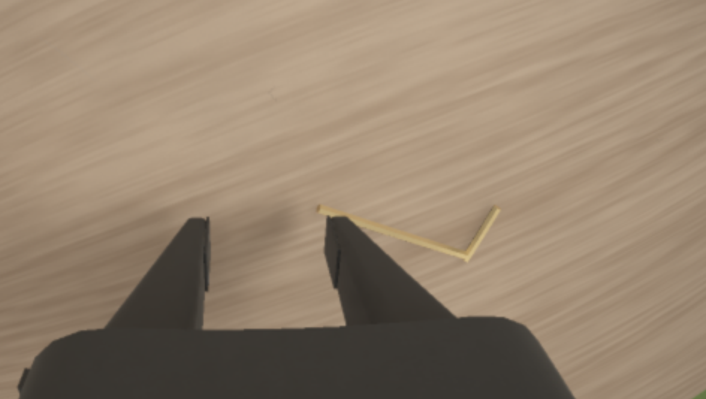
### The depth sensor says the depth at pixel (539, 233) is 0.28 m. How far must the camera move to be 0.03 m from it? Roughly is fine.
0.25 m

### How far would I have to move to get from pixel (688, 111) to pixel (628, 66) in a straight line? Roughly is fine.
~0.06 m

